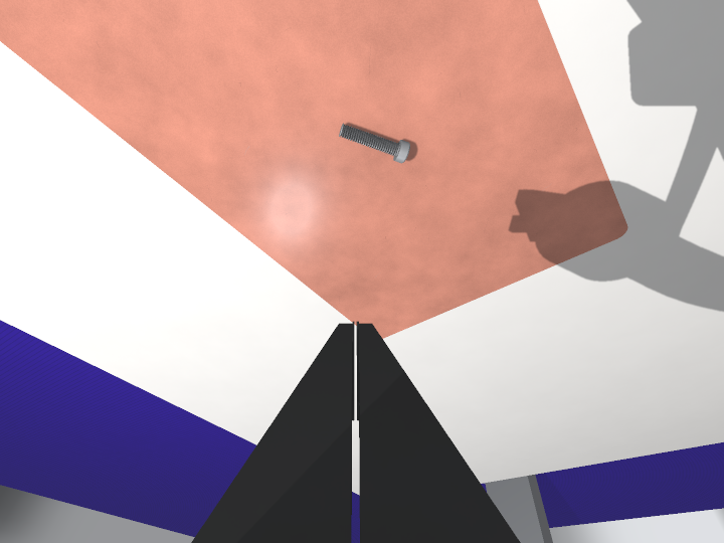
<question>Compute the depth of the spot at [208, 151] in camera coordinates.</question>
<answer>about 30.1 cm</answer>
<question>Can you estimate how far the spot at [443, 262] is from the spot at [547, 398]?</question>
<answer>about 31.2 cm</answer>
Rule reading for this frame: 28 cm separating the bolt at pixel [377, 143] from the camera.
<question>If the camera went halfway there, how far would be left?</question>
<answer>14 cm</answer>
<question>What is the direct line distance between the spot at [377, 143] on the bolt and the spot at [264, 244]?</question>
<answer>about 14.7 cm</answer>
